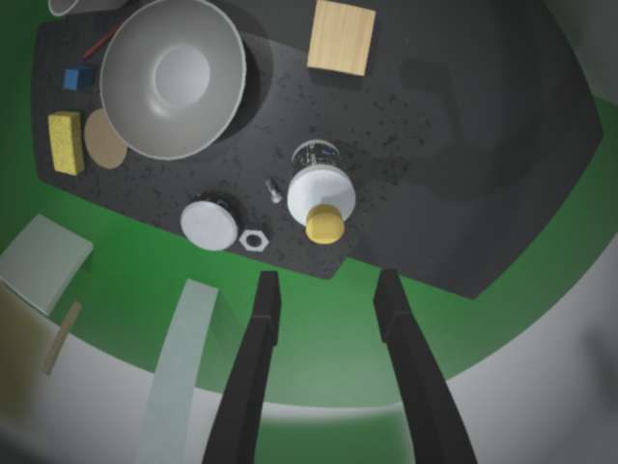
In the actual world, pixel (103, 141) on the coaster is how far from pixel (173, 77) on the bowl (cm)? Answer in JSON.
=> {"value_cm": 15.4}
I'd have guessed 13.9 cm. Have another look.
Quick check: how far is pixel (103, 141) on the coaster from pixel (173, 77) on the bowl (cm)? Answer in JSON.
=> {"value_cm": 15.4}
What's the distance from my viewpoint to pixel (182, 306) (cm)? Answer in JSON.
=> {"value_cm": 127.8}
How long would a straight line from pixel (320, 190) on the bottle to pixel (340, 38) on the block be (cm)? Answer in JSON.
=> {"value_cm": 14.7}
